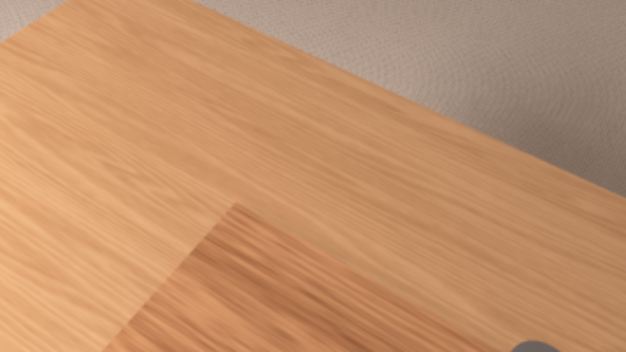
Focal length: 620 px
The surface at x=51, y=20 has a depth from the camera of 63 centimetres.
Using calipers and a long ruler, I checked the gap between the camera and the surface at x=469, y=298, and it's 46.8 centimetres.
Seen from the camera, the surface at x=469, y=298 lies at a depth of 46.8 centimetres.
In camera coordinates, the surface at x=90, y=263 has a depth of 45.3 centimetres.
